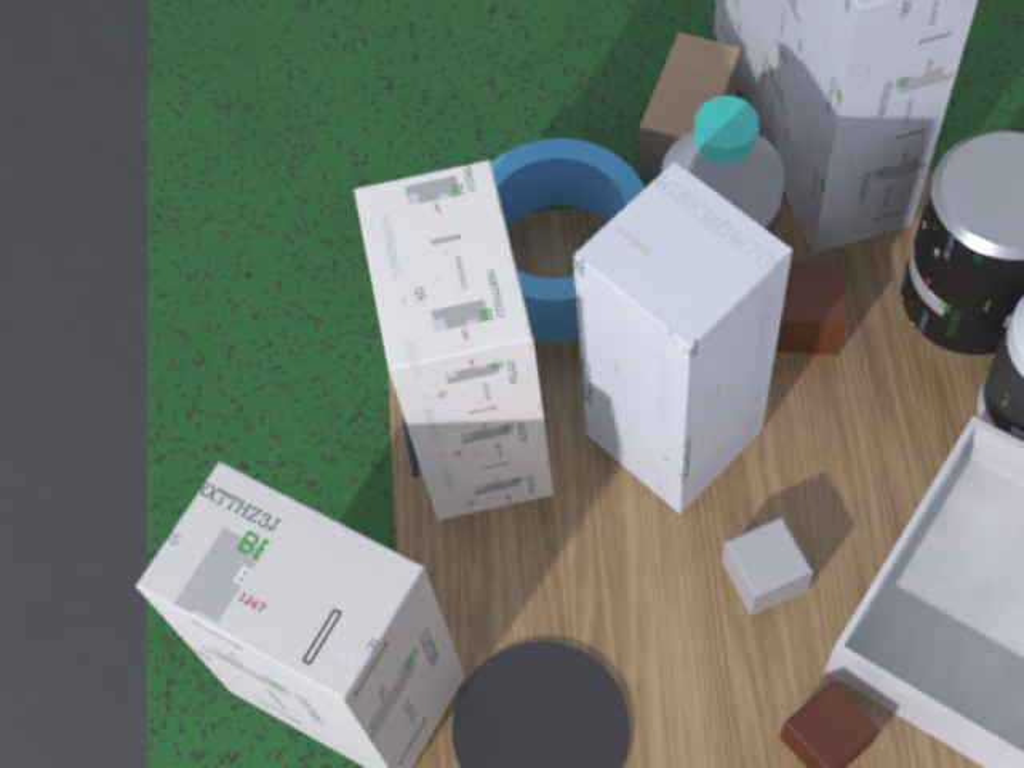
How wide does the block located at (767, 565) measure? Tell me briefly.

Measured across, the block located at (767, 565) comes to 36 mm.

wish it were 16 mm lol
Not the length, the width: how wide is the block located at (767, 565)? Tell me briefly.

The block located at (767, 565) has a width of 36 mm.

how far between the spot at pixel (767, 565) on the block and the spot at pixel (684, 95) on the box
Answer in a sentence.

The direct distance between the spot at pixel (767, 565) on the block and the spot at pixel (684, 95) on the box works out to 270 mm.

